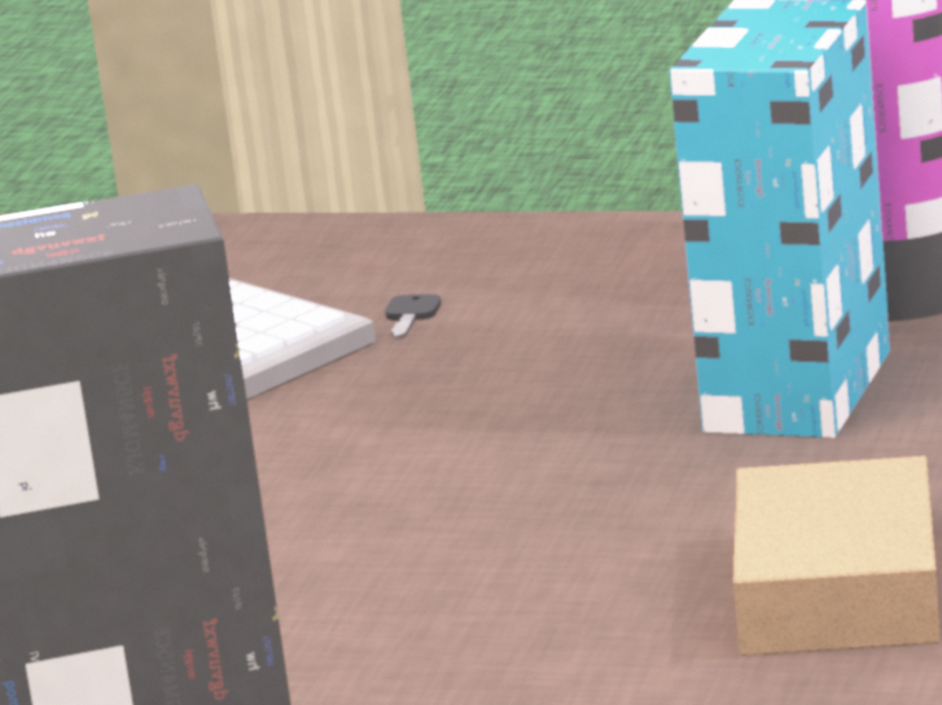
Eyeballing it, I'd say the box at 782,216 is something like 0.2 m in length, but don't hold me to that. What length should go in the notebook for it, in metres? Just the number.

0.19

